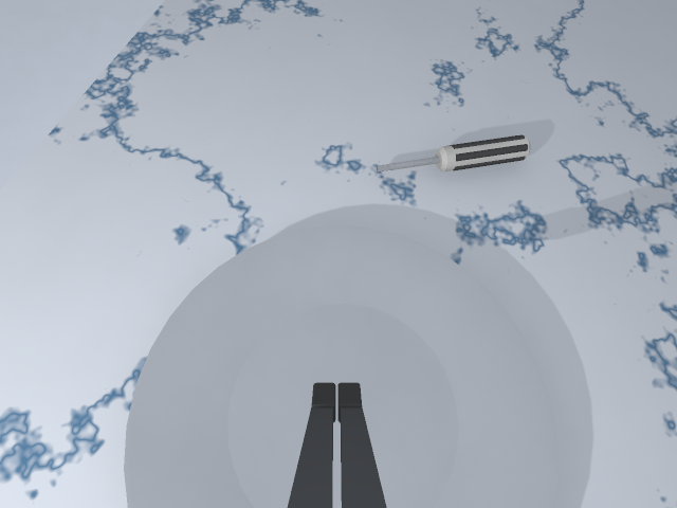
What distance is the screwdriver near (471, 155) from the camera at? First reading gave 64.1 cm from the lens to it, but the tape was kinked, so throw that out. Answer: The distance from the camera to the screwdriver near (471, 155) is 30.5 cm.
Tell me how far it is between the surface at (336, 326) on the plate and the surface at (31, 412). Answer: A straight line from the surface at (336, 326) on the plate to the surface at (31, 412) would be 18.4 cm long.
